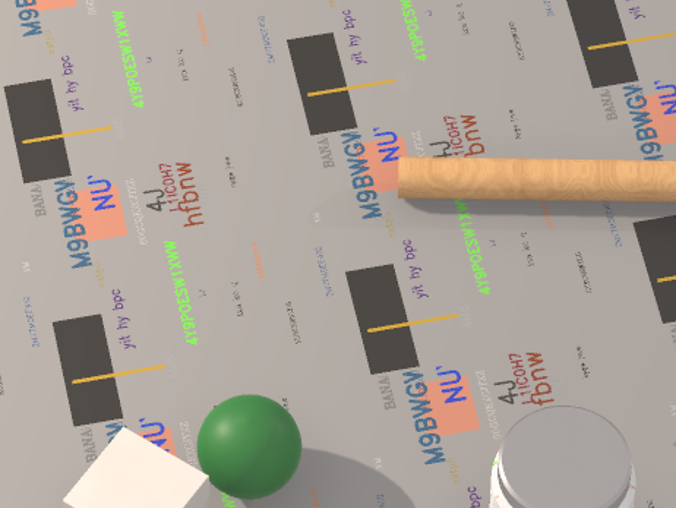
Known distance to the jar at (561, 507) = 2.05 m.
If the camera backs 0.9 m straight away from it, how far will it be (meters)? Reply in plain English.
It works out to 2.95 m.
